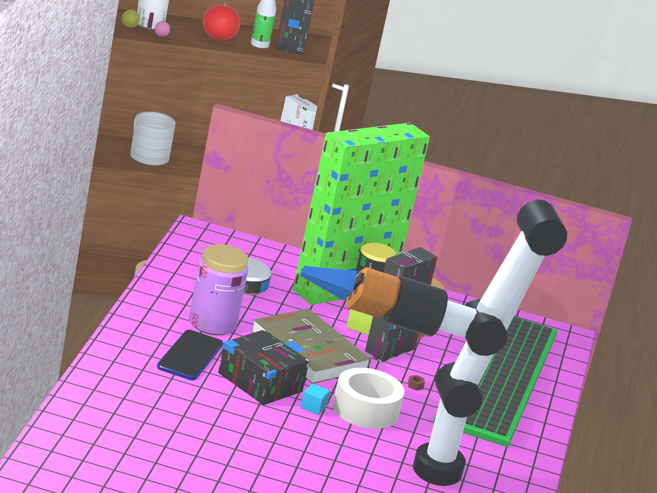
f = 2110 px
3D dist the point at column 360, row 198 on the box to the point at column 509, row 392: 0.43 m
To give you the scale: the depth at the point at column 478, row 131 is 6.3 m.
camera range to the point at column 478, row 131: 6.3 m
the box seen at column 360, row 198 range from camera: 3.76 m
